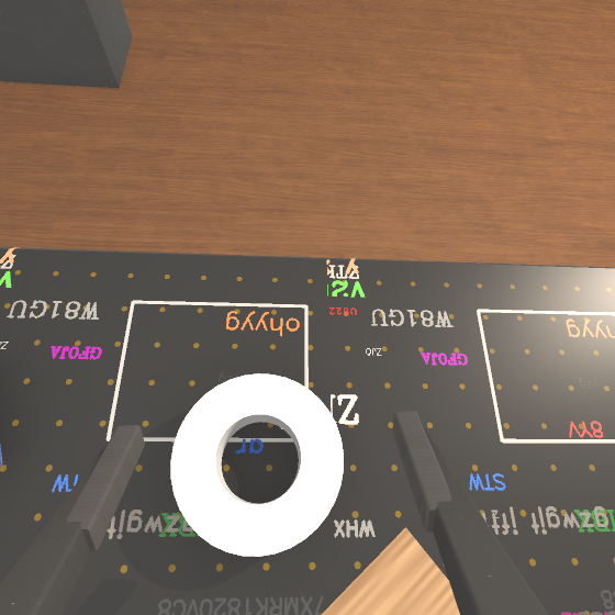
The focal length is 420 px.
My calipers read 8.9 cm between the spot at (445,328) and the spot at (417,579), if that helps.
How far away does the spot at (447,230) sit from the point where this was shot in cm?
Depth: 97.6 cm.
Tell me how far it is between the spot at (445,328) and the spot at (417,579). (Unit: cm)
It's 8.9 cm.
